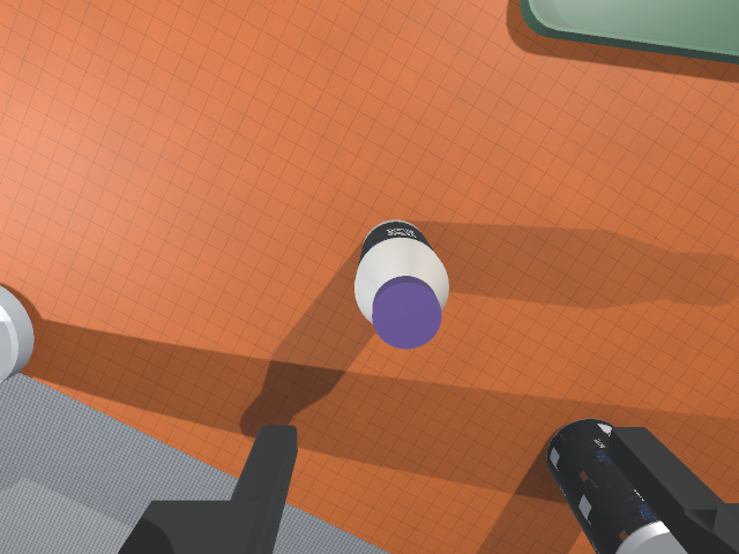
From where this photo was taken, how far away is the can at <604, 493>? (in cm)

Somewhere near 30.9 cm.

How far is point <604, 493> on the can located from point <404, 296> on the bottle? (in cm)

I'd say 22.1 cm.

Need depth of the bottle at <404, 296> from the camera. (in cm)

20.1 cm.

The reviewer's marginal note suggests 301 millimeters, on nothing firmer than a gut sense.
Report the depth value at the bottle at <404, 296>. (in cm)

It's roughly 20.1 cm from the lens.

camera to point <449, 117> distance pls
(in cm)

The camera is 33.8 cm from point <449, 117>.

